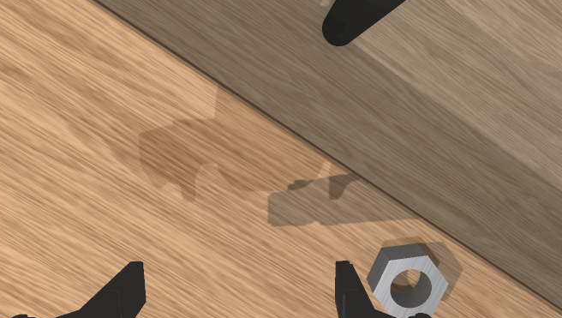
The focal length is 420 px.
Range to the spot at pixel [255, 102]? 111.7 cm
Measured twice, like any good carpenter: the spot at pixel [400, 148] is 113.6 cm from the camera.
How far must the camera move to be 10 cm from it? 103.6 cm
